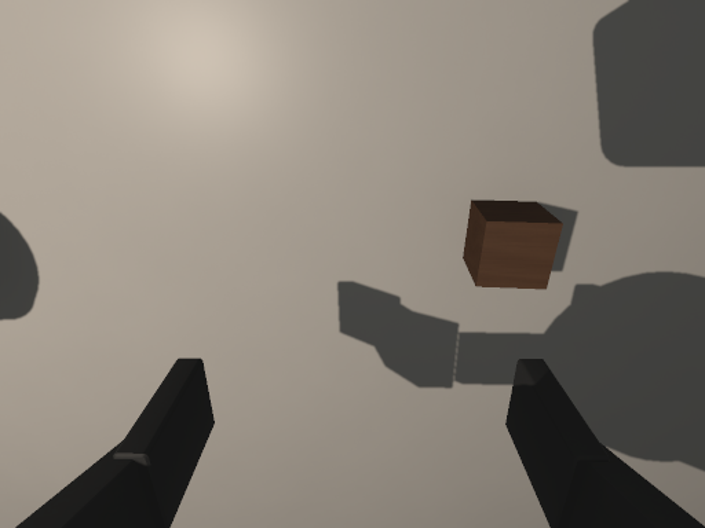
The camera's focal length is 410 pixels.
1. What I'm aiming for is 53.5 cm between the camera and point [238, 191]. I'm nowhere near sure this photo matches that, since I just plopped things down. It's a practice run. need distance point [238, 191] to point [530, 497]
Around 25.1 cm.
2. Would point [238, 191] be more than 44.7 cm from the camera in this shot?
no
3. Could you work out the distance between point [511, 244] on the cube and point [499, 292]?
About 4.6 cm.
